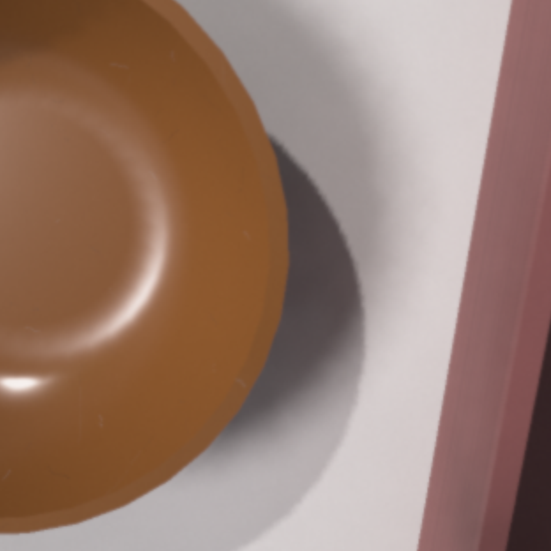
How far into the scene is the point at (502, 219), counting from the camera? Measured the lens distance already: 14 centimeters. 14 centimeters
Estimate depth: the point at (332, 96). 15.8 centimeters
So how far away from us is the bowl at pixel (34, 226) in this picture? 16.2 centimeters
